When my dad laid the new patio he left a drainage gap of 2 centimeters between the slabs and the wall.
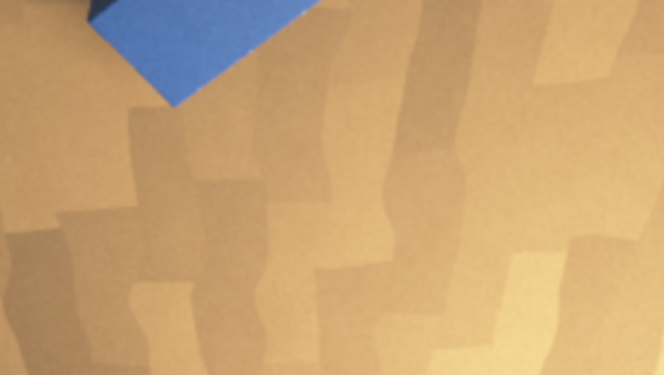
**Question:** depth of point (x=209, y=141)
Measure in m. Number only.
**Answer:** 0.331

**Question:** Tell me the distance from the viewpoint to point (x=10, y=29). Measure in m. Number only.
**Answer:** 0.294

